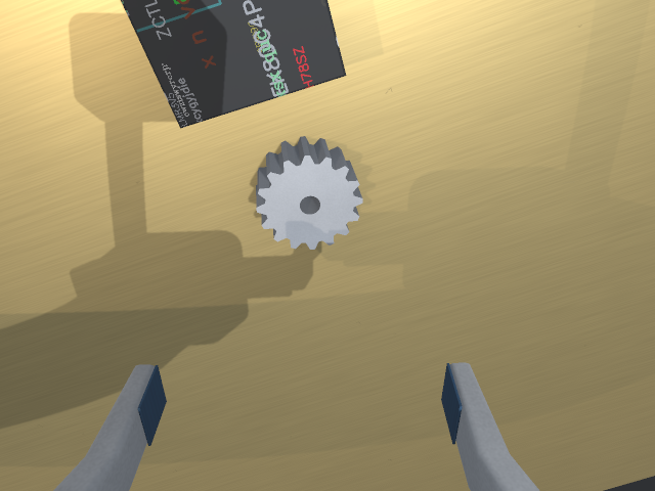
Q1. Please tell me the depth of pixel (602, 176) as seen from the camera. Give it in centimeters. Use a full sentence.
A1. Seen from the camera, pixel (602, 176) lies at a depth of 26.4 centimeters.

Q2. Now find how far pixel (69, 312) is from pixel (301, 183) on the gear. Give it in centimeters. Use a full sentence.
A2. Between pixel (301, 183) on the gear and pixel (69, 312), the distance is 15.3 centimeters.

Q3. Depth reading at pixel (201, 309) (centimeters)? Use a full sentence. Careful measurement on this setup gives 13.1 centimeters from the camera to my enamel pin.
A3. The distance from the camera to pixel (201, 309) is 27.9 centimeters.

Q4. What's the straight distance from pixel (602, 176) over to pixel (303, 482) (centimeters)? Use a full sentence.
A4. A straight line from pixel (602, 176) to pixel (303, 482) would be 30.1 centimeters long.

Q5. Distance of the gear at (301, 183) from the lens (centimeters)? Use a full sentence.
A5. The z-distance from the camera to the gear at (301, 183) is 21.9 centimeters.

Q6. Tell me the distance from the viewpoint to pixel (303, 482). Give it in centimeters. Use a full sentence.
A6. Relative to the camera, pixel (303, 482) sits at a depth of 38.4 centimeters.

